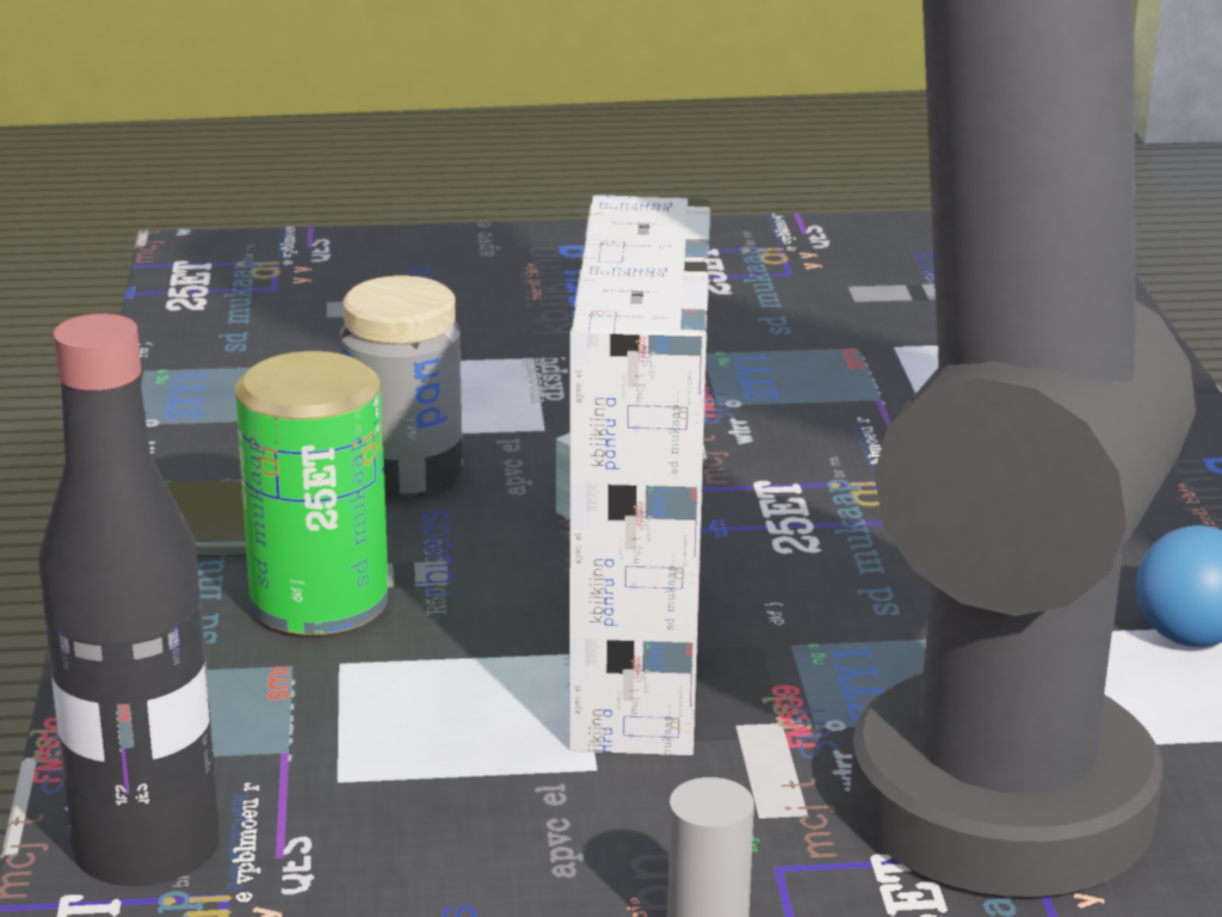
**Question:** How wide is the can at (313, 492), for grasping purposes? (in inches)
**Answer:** 2.5 in

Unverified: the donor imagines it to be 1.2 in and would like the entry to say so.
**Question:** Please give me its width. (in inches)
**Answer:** 2.5 in

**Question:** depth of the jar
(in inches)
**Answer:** 47.5 in

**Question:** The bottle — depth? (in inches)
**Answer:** 35.3 in

